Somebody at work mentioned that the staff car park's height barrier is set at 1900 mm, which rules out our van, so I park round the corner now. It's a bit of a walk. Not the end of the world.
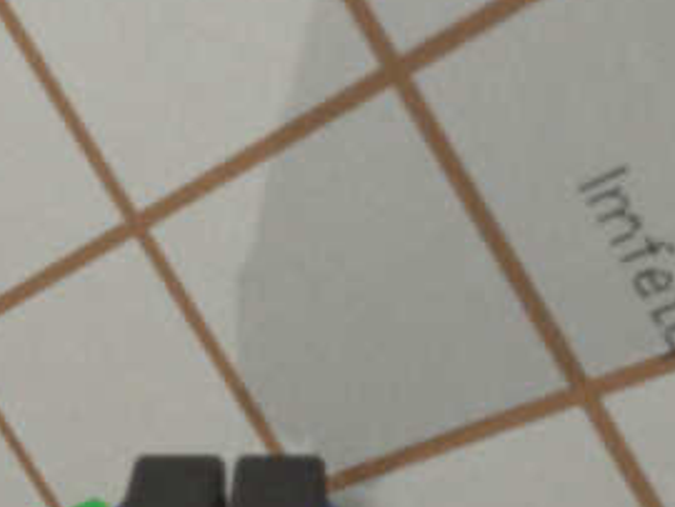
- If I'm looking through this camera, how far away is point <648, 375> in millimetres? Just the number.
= 103
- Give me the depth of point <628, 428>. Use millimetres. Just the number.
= 106
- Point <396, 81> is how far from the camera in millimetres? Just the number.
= 102
